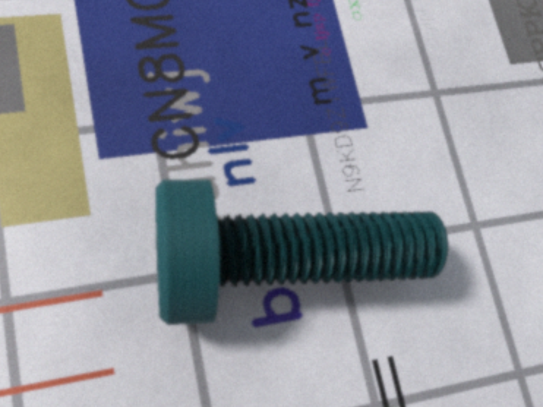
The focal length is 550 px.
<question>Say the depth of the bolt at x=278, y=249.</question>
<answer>About 0.113 m from the camera.</answer>
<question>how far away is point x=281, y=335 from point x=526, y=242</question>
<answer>Just about 0.073 m.</answer>
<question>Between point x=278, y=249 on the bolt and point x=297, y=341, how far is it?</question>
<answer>The distance is about 0.029 m.</answer>
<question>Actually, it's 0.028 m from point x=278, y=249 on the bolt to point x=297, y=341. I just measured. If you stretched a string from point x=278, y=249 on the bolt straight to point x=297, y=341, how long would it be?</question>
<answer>Straight line: 0.028 m.</answer>
